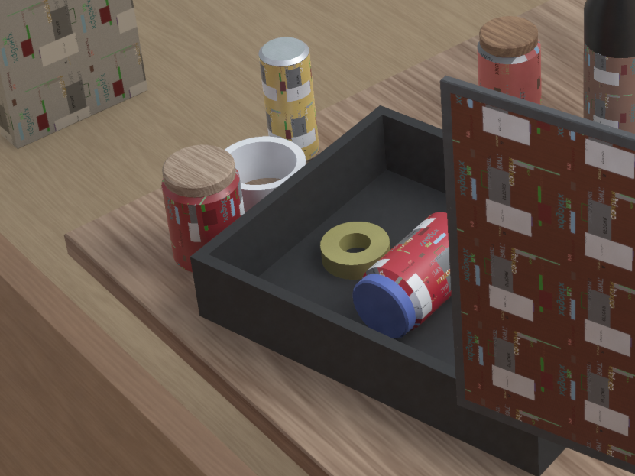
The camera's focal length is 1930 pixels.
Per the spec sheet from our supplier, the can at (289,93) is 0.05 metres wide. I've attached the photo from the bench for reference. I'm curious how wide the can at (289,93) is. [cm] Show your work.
Real span ≈ 5.0 cm (your figure)
Answer: 5.0 cm
